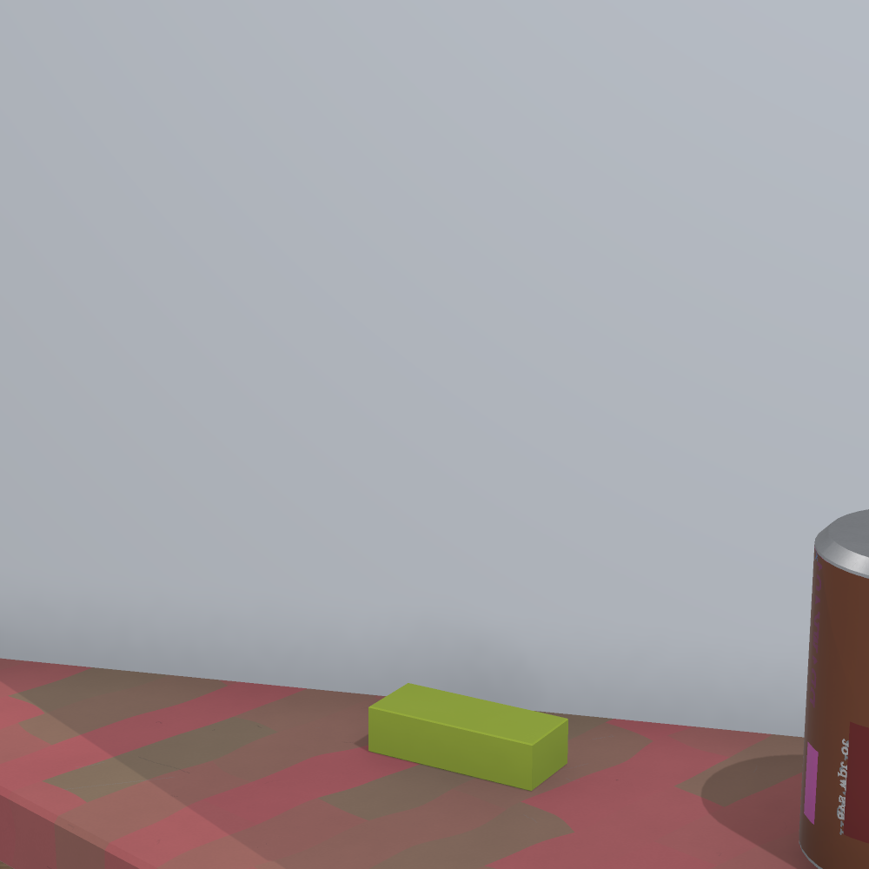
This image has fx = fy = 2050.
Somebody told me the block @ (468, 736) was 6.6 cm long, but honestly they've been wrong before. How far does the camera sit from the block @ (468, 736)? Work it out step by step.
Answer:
True size: about 7.3 cm
Edges: (369, 714), (566, 758)
Size in the image = sqrt((566 - 369)^2 + (758 - 714)^2) = 202 px
Depth = focal length * true size / size in the image = 2050 * 7.3 / 202 = 74.1 cm
